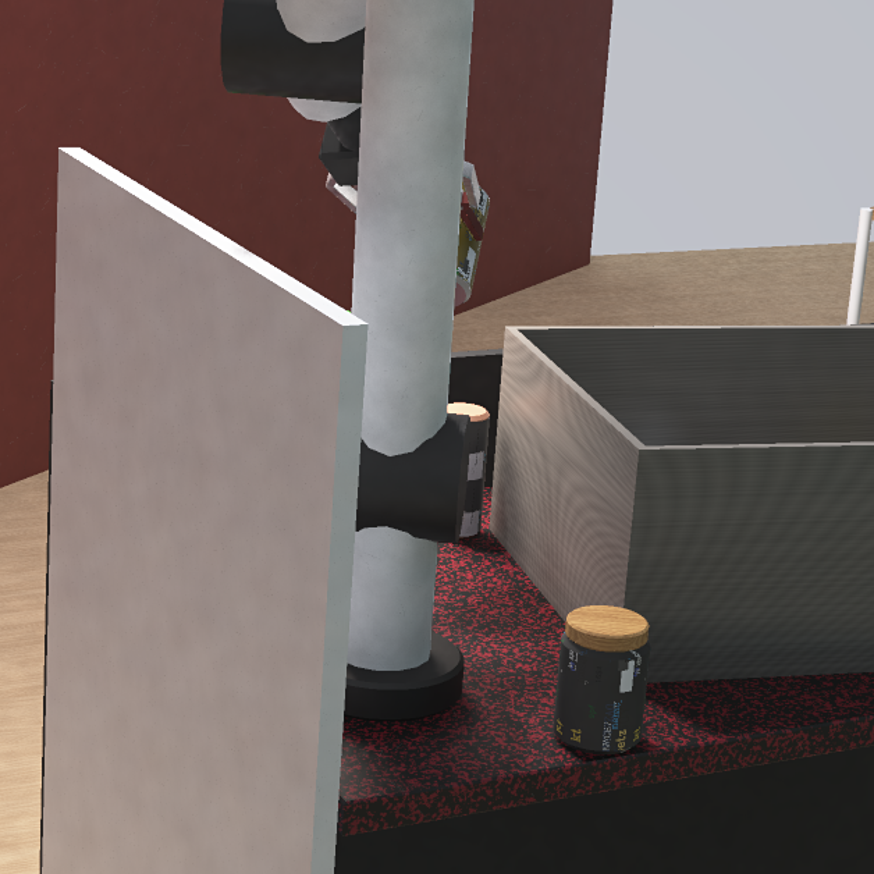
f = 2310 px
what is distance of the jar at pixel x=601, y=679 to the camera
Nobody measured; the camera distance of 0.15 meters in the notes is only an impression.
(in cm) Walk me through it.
True span ≈ 12.3 cm
Edge pixels: (594, 753), (609, 605)
Apparent span = √((609 - 594)² + (753 - 605)²) = 149 px
Depth = focal length · true span / apparent span = 2310 · 12.3 / 149 = 190.7 cm
